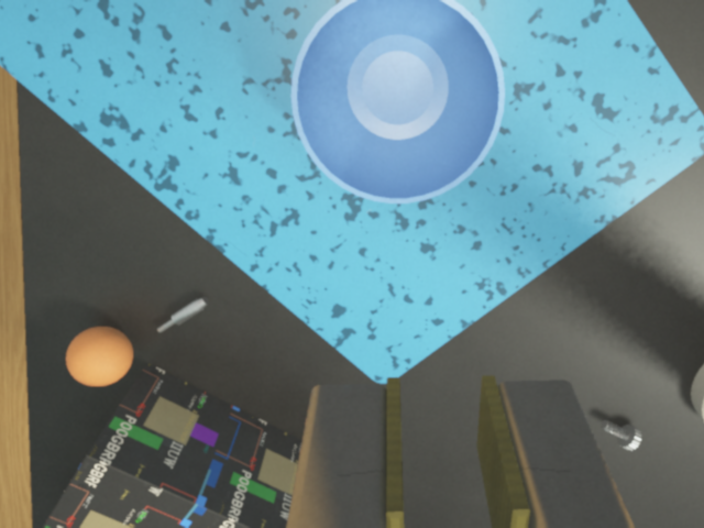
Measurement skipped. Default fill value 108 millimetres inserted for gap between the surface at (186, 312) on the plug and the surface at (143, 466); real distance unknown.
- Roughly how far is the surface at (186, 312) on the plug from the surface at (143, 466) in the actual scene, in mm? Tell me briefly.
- Around 105 millimetres.
